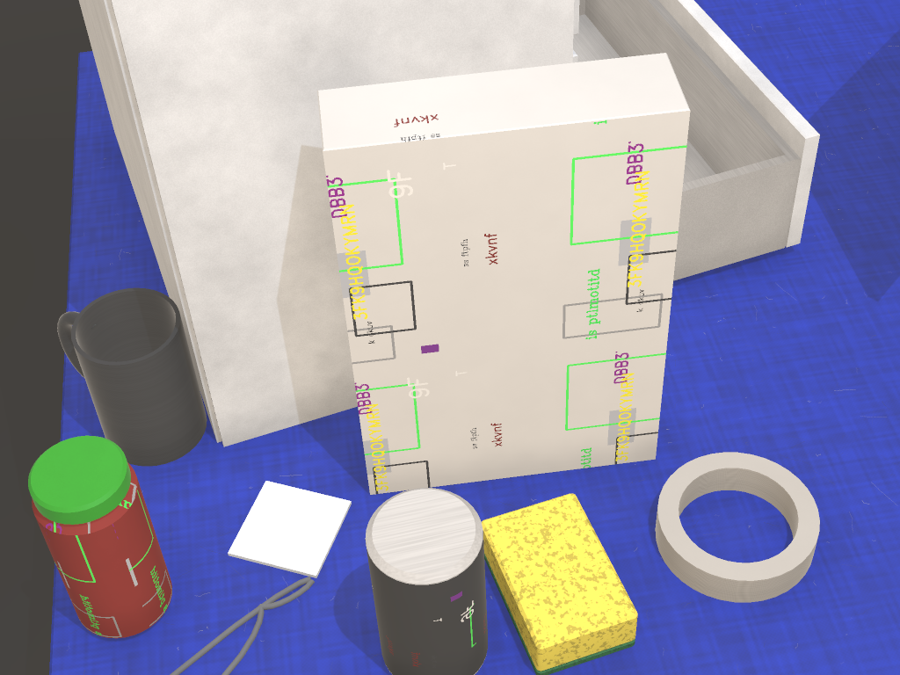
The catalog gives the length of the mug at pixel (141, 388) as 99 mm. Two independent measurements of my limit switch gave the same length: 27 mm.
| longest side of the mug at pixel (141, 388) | 99 mm |
